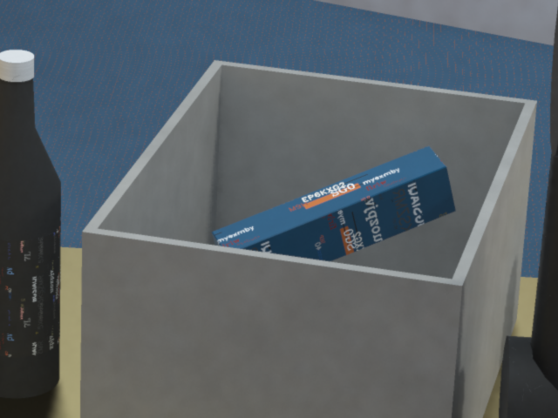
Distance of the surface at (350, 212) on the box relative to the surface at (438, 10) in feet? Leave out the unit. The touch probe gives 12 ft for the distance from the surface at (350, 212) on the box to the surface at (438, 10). 12
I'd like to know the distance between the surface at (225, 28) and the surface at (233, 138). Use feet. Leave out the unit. 10.9
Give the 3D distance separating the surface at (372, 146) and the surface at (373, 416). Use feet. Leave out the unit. 1.3
